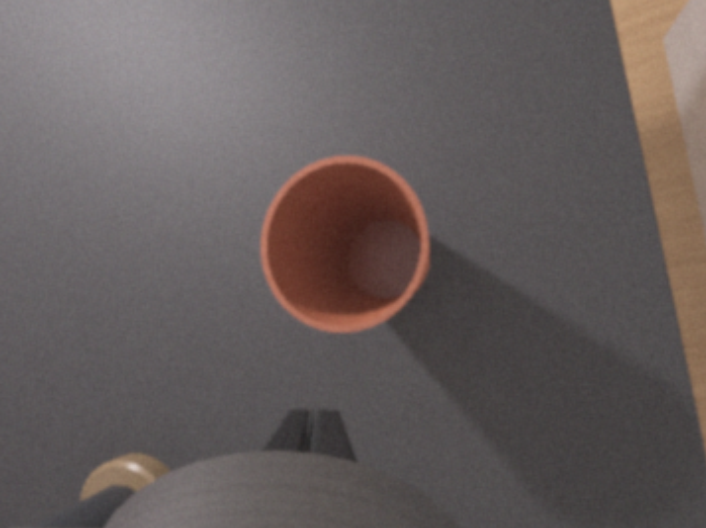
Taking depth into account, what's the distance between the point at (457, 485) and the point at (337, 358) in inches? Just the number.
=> 4.5
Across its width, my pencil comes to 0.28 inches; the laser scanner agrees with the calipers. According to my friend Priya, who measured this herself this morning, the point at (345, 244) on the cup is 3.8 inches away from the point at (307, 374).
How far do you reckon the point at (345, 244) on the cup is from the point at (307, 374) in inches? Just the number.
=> 3.8
